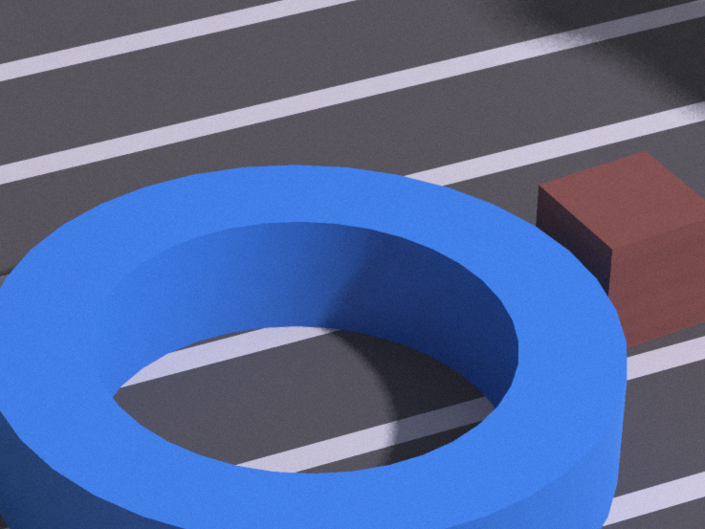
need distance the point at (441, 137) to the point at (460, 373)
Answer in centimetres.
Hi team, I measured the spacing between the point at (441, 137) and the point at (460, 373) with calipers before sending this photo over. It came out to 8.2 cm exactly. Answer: 8.2
